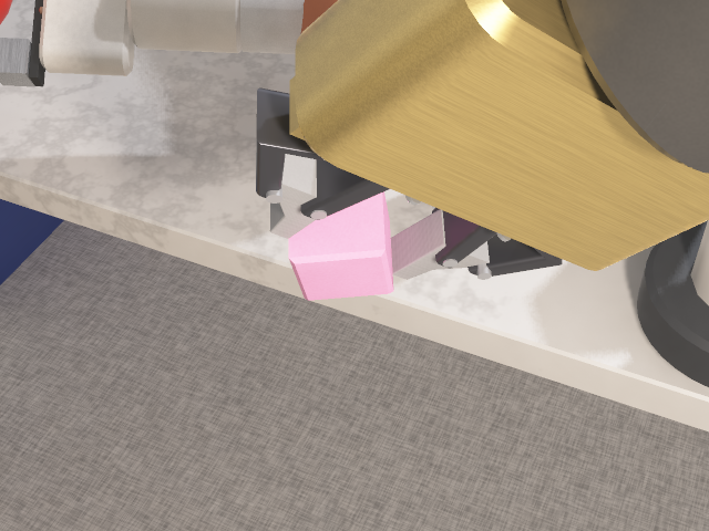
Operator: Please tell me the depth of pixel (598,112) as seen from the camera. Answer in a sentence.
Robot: The z-distance from the camera to pixel (598,112) is 8.6 in.
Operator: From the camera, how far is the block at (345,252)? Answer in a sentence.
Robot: The depth of the block at (345,252) is 11.4 in.
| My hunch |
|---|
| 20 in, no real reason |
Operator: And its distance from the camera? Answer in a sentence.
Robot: The block at (345,252) is at a depth of 11.4 in.
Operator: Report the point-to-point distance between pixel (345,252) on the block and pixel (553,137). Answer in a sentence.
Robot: The segment joining pixel (345,252) on the block and pixel (553,137) has a length of 3.3 in.
